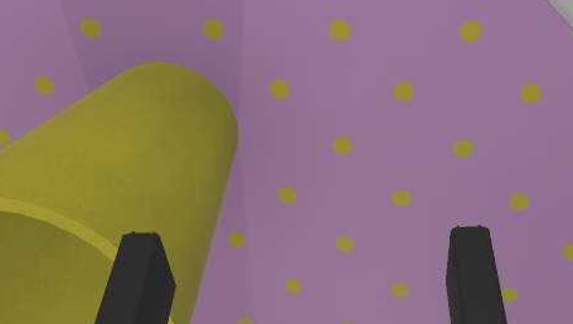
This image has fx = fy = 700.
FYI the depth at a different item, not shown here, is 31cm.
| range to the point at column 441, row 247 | 24cm |
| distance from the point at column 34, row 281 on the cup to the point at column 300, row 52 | 10cm |
